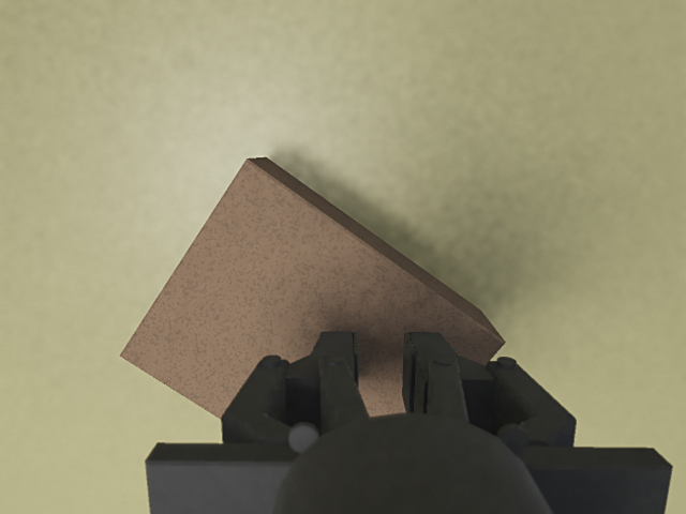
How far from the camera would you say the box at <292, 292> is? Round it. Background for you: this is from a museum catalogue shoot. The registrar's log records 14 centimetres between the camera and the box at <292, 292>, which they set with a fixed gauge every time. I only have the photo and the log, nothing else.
14 centimetres.
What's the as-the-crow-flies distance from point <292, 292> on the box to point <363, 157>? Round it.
6 centimetres.
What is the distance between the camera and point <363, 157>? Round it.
16 centimetres.
